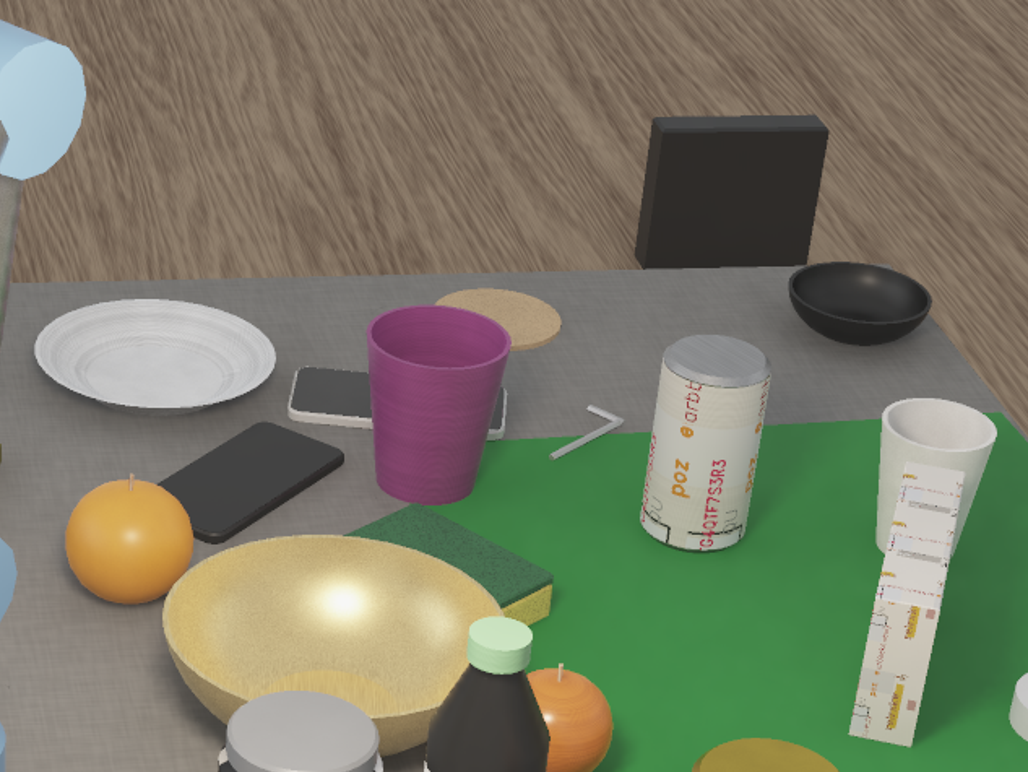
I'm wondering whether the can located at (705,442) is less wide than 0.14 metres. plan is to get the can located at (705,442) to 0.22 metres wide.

yes

